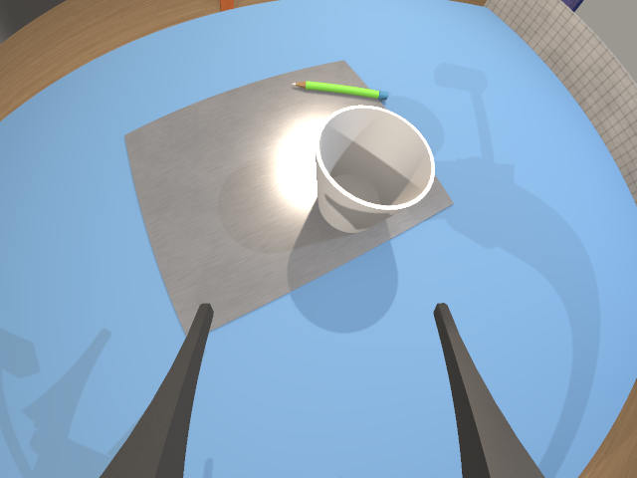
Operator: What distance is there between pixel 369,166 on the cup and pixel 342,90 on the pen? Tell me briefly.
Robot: Around 117 mm, point to point.
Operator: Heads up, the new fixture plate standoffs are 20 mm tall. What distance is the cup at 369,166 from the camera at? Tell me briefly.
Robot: Looks like 256 mm.
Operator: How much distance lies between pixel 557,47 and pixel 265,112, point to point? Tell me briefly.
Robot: Just about 738 mm.
